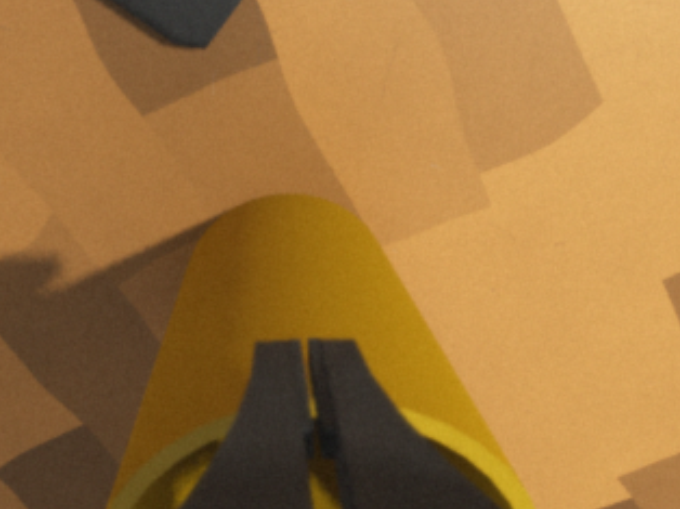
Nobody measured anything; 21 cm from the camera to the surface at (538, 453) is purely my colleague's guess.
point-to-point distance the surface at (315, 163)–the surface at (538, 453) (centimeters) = 10.5
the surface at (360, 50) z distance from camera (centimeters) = 21.2
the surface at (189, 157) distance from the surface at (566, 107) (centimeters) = 8.6
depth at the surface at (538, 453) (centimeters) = 26.9
